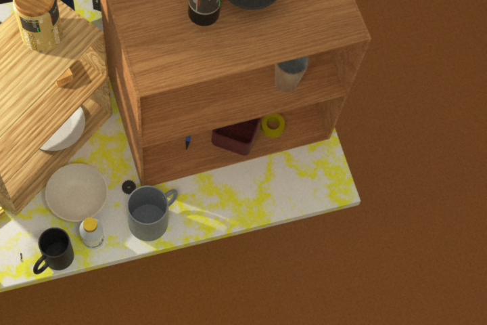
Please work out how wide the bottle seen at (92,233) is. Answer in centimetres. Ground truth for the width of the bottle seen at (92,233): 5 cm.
I'll go with the given 5 cm.
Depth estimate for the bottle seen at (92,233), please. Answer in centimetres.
The depth is 209 cm.
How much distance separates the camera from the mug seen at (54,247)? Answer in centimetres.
217 cm from the camera.
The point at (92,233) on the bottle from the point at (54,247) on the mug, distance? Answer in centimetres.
It comes to 13 cm.
